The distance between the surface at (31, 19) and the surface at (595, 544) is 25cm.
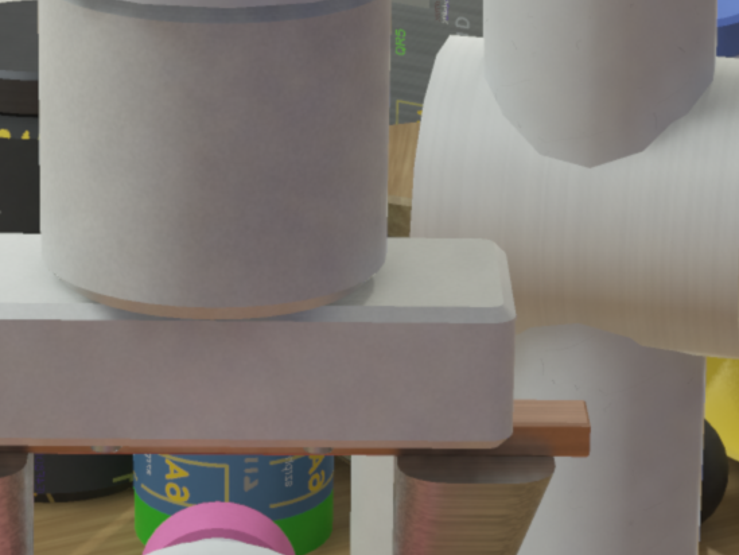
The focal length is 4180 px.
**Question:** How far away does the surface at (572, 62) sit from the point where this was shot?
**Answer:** 75.9cm from the camera.

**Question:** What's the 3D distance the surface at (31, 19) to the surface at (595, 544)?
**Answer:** 25cm

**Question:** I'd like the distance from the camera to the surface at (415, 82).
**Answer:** Depth: 104.4cm.

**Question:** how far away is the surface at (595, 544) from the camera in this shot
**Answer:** 79.9cm.

